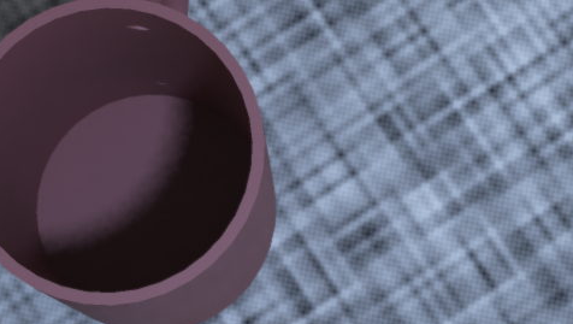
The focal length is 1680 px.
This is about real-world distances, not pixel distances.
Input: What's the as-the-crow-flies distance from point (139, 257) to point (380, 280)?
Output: I'd say 75mm.
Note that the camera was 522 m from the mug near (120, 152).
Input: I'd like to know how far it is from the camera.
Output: That 522 m doesn't fit this picture. I'd estimate 522mm.
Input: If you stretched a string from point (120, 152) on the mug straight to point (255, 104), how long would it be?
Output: 117mm
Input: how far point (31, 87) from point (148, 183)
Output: About 74mm, straight-line.
